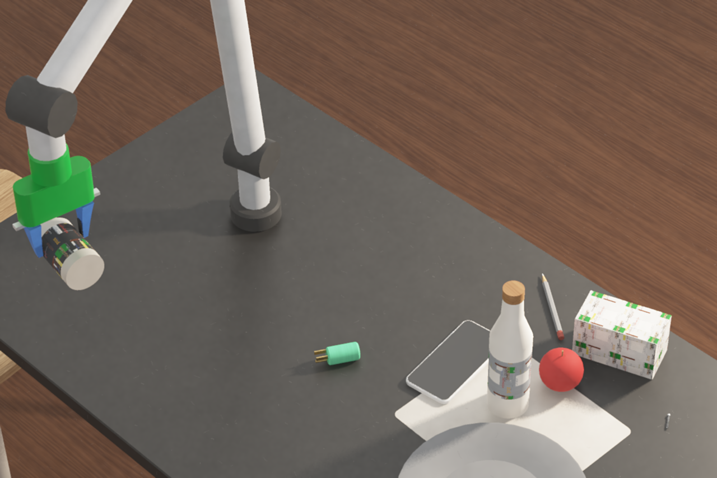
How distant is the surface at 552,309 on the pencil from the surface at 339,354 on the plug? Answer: 0.33 meters.
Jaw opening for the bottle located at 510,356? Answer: 0.06 meters.
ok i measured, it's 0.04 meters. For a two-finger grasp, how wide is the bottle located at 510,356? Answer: 0.04 meters.
